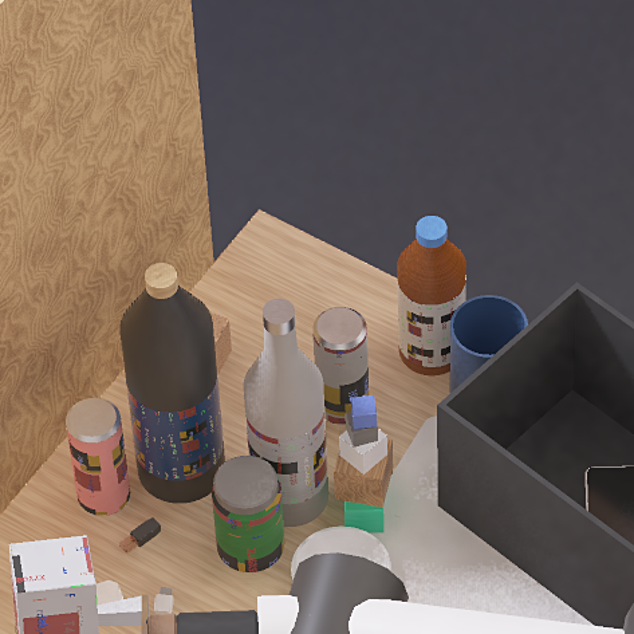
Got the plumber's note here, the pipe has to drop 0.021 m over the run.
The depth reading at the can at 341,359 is 3.4 m.
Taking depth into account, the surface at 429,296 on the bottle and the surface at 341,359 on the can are 0.1 m apart.
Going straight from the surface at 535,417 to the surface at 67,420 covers 0.5 m.
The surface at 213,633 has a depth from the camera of 3.1 m.
